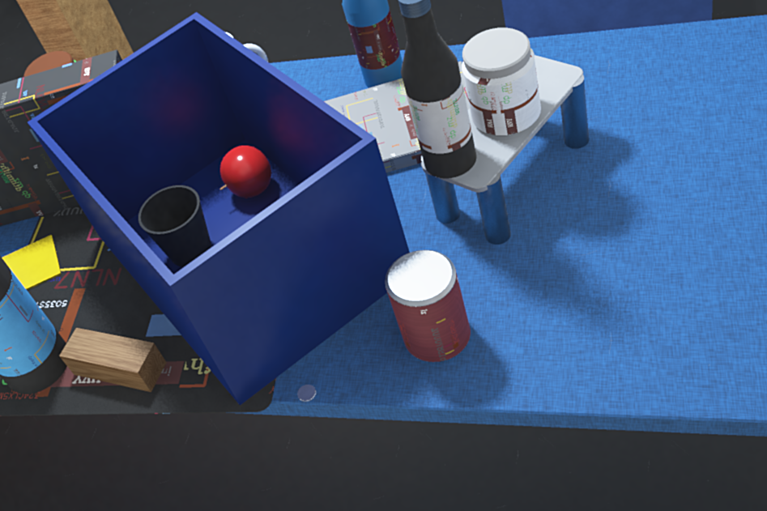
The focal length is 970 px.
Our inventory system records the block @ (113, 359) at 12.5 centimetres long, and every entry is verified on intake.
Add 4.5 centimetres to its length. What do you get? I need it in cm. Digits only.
17

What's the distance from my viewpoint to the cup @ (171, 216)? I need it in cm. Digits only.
127.7

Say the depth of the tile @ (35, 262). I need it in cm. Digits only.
135.7

